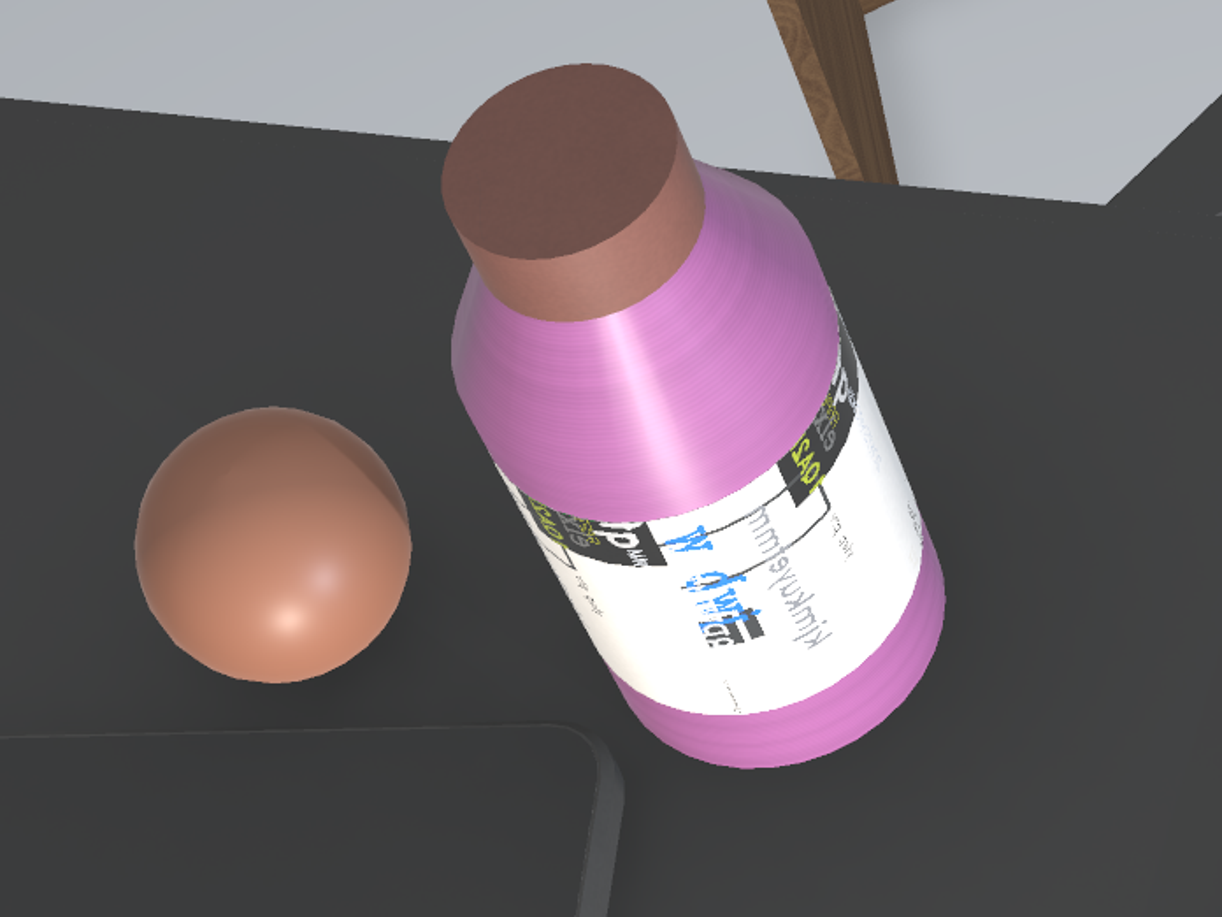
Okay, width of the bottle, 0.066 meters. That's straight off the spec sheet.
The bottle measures 0.066 meters across.
